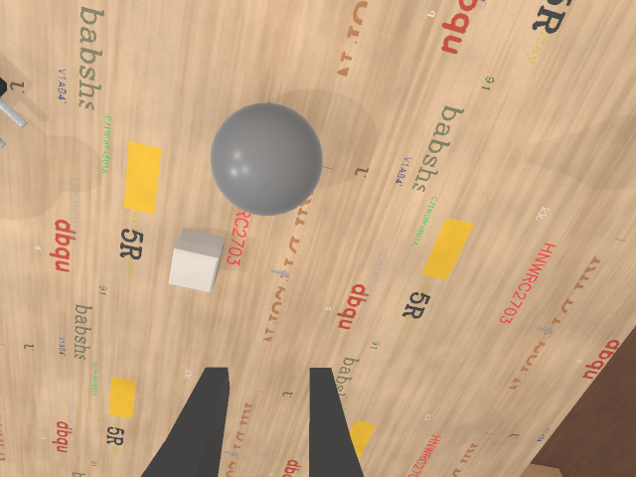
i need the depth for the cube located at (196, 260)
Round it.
0.29 m from the camera.
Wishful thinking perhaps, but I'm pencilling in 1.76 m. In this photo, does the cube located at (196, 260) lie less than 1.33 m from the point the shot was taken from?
yes
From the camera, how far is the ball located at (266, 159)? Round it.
Close to 0.22 m.
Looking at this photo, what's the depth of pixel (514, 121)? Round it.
The camera is 0.27 m from pixel (514, 121).
